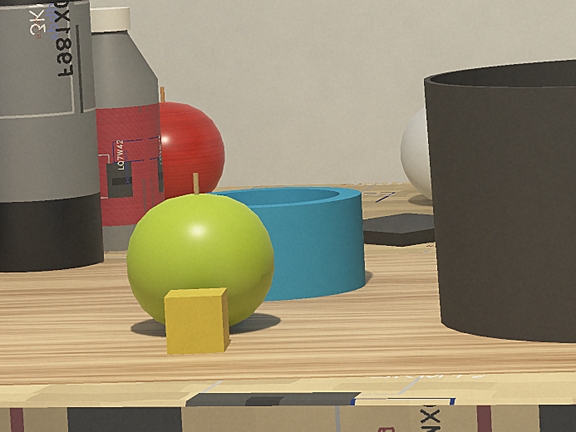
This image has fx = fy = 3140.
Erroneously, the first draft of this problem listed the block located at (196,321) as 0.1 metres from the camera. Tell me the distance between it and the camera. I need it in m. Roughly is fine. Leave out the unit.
1.4
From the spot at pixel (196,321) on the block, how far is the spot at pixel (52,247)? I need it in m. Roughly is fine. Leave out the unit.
0.3
